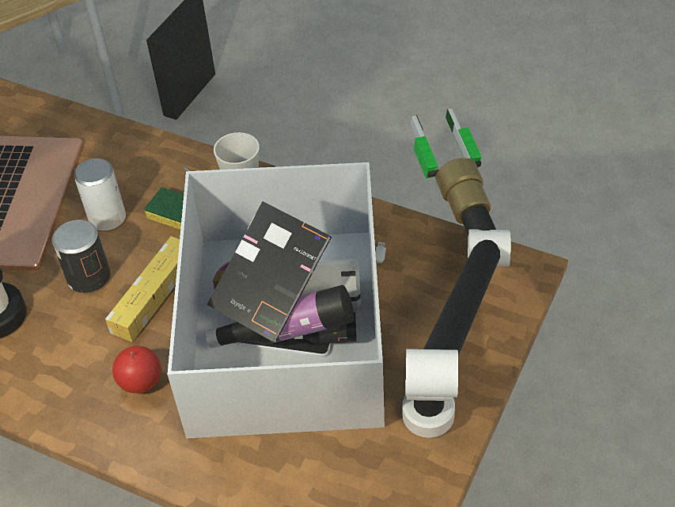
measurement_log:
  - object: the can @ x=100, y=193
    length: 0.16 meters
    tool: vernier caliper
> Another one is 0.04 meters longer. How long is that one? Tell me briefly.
Going by the figure you gave, it's 0.2 meters.
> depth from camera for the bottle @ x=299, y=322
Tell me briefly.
1.98 meters.
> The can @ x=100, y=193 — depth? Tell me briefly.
2.21 meters.
